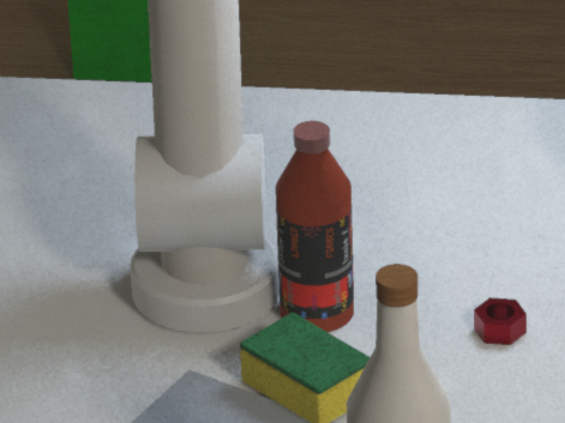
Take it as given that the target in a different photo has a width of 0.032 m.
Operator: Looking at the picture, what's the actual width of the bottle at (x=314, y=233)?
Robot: 0.06 m.
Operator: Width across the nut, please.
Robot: 0.04 m.
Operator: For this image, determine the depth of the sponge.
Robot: 2.86 m.
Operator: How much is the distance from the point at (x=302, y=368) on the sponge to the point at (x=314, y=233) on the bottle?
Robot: 0.12 m.
